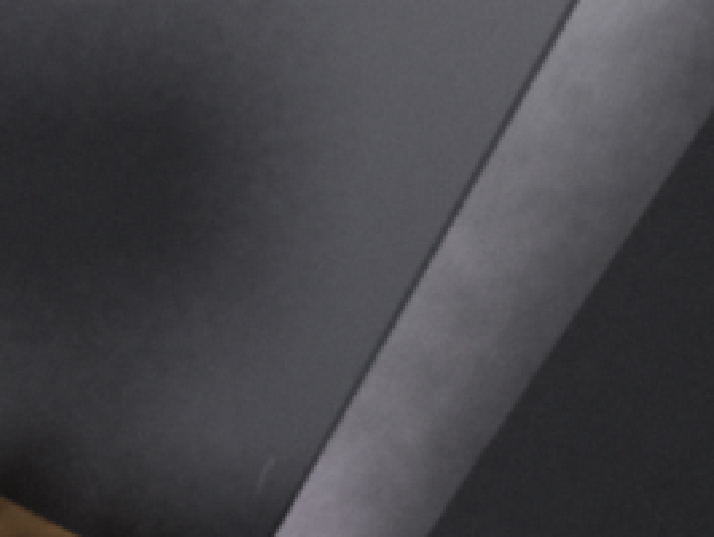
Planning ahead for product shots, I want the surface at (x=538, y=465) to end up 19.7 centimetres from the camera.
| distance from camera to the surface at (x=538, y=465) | 99.8 centimetres |
